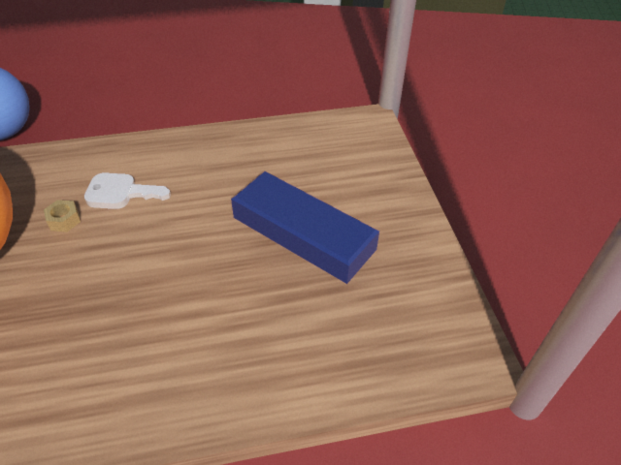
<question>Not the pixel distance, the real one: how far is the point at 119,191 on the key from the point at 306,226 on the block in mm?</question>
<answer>92</answer>
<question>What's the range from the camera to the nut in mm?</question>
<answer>248</answer>
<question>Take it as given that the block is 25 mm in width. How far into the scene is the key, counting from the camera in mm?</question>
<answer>260</answer>
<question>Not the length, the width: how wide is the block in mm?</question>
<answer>25</answer>
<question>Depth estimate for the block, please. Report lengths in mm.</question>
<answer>232</answer>
